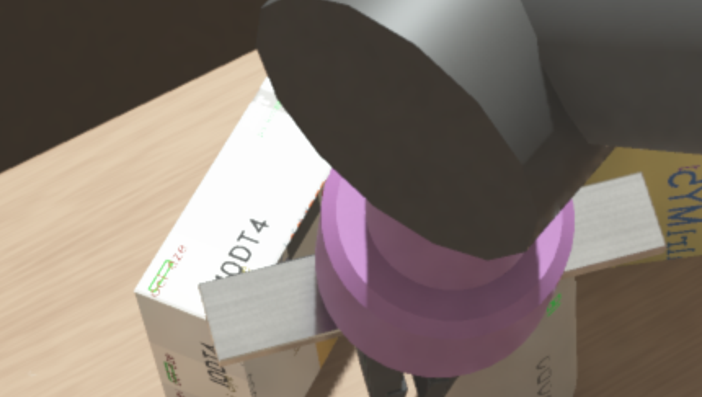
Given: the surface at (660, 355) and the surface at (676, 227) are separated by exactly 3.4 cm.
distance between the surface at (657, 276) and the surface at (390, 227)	23.6 cm
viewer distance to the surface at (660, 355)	67.7 cm
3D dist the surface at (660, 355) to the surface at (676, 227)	3.4 cm
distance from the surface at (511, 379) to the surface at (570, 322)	2 cm
